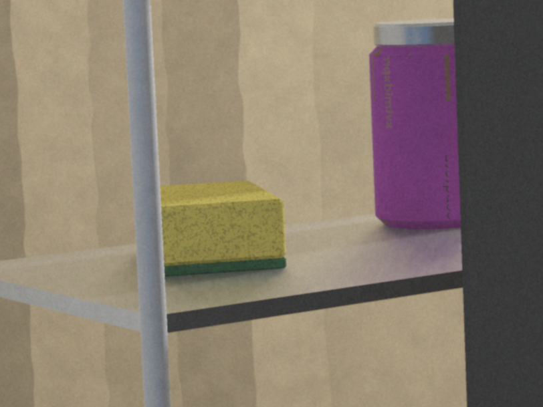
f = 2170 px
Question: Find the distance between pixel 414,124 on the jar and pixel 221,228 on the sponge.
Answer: Straight line: 7.6 in.

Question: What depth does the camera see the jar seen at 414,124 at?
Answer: The depth is 54.1 in.

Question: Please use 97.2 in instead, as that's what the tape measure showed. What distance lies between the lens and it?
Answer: The depth is 97.2 in.

